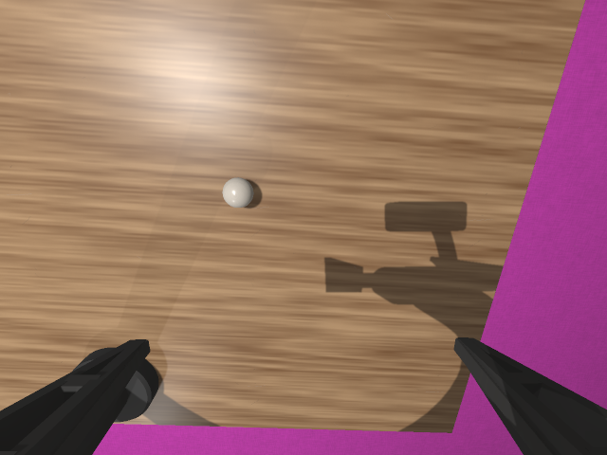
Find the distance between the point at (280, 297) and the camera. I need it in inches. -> 11.2 inches
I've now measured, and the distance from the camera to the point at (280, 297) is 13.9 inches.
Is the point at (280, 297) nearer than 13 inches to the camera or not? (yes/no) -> No
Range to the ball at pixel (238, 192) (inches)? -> 11 inches
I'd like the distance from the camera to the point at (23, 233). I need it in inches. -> 12.7 inches
